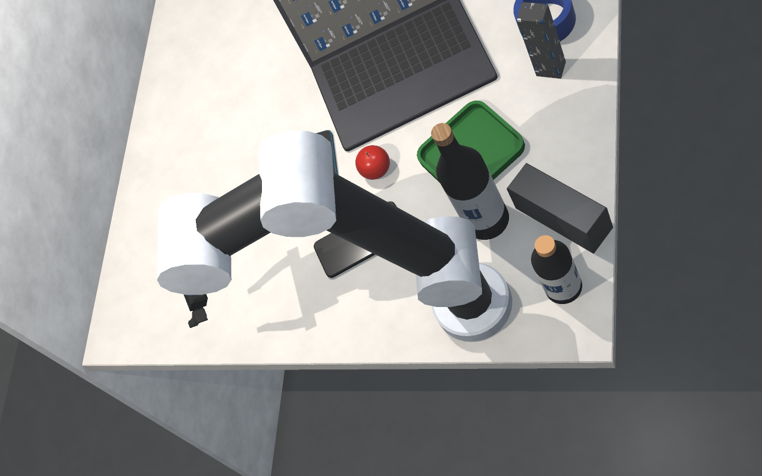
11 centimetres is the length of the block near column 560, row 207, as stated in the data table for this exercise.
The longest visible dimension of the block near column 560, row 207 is 11 centimetres.
